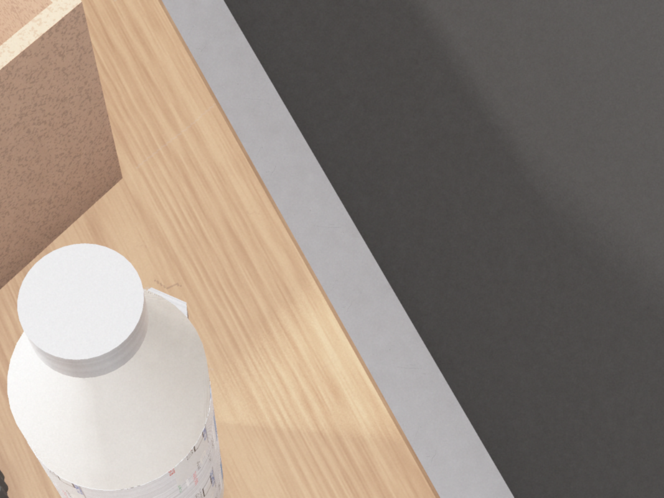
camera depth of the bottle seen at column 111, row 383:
317 millimeters
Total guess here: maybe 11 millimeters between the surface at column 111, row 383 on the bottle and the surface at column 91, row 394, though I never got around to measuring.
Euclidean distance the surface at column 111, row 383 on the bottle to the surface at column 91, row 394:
6 millimeters
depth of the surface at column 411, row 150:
982 millimeters
